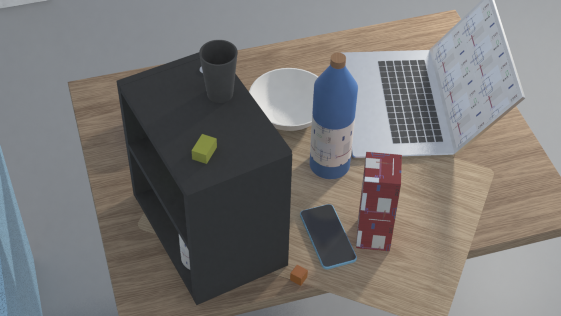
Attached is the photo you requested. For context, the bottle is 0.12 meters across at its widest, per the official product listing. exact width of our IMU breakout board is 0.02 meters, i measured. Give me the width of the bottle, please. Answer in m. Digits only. 0.12
